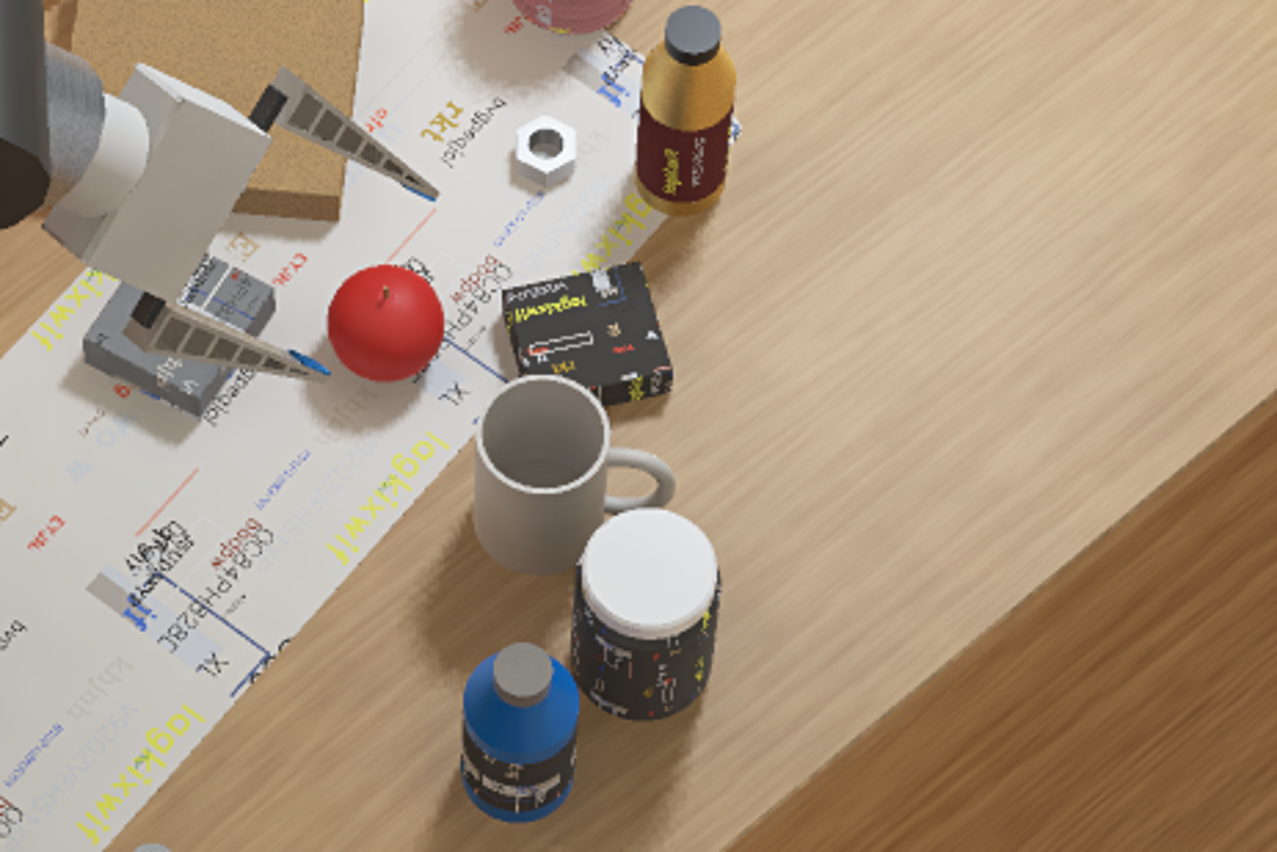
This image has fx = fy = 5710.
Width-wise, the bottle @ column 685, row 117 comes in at 5 cm.
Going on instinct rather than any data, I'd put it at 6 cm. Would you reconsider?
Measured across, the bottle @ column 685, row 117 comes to 5 cm.
